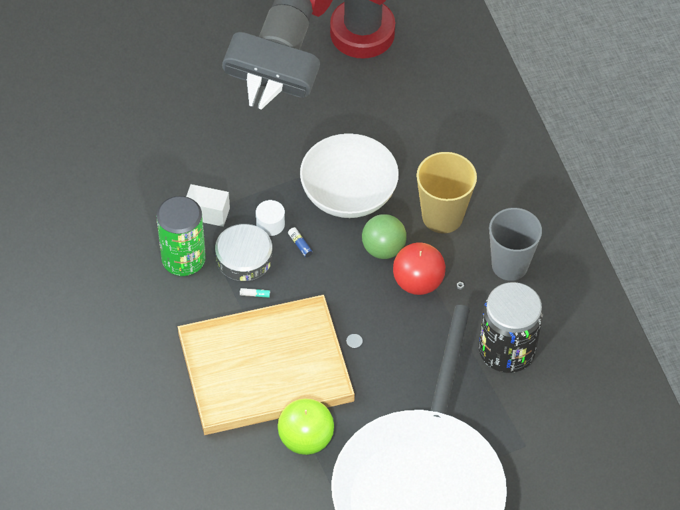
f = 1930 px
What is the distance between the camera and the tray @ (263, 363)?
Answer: 9.2 feet.
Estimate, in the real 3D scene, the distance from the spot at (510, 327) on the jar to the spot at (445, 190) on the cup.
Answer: 1.1 feet.
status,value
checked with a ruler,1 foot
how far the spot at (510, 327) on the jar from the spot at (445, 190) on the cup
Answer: 1 foot.
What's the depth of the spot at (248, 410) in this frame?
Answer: 8.4 feet.
